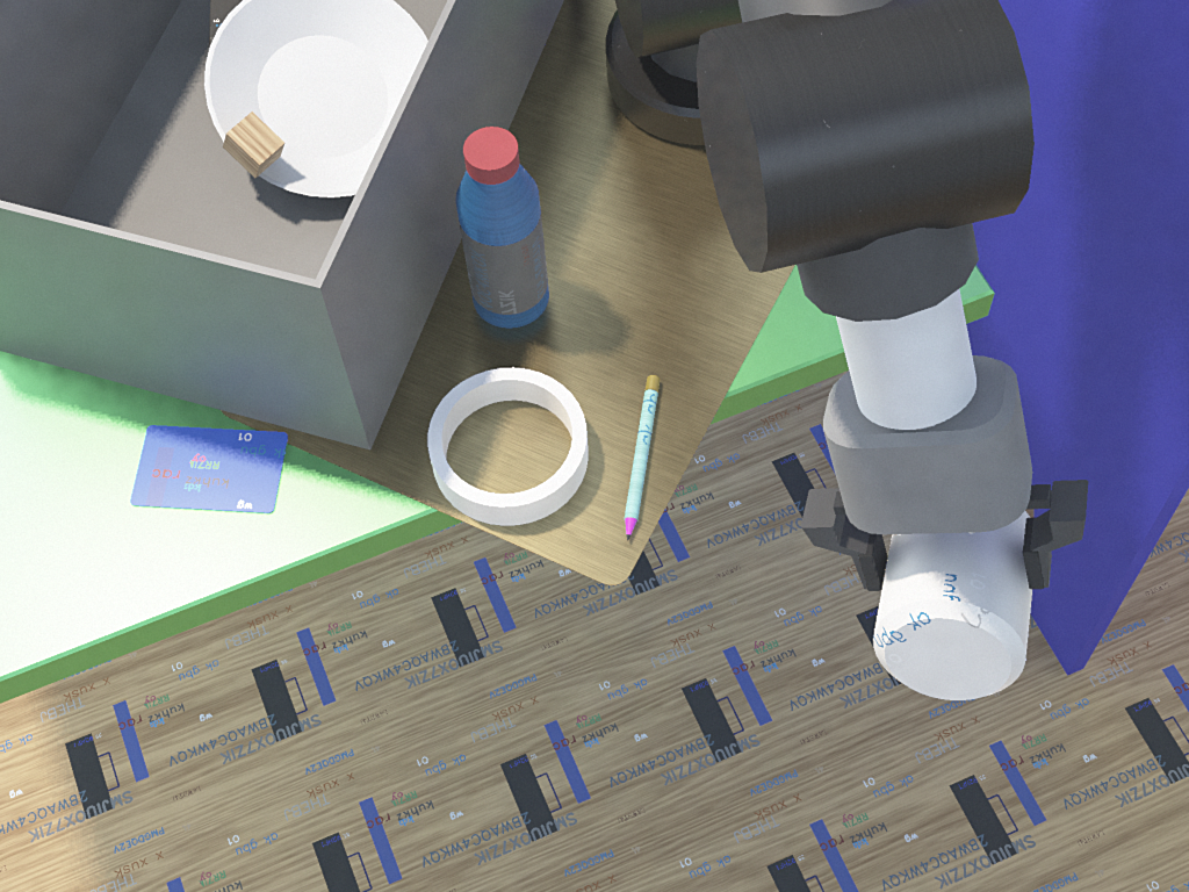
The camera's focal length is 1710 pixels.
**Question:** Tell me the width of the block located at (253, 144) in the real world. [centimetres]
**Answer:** Approx. 3.2 cm.

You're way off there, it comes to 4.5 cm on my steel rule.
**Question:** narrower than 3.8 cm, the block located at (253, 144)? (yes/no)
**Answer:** No.

